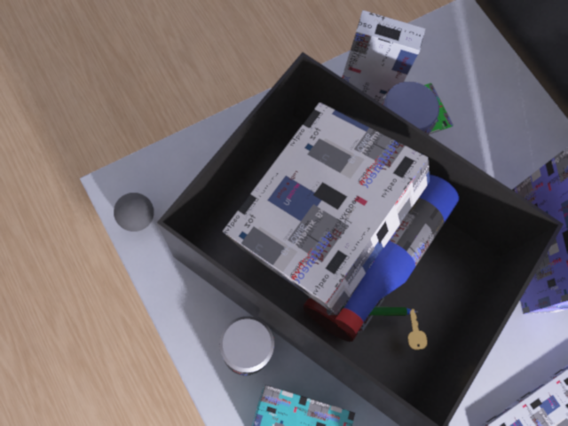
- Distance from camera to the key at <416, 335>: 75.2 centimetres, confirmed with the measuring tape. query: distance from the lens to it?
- 75.2 centimetres.
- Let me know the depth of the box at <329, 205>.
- About 66.3 centimetres.
